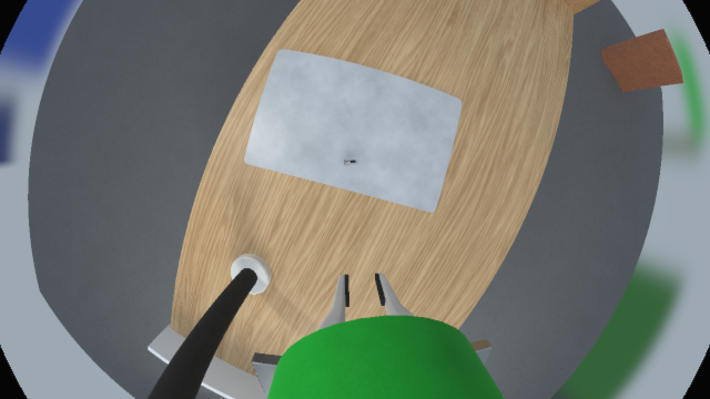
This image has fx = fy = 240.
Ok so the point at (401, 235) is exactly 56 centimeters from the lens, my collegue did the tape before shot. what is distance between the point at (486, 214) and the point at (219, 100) 171.5 centimeters
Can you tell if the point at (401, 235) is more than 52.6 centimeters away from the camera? yes
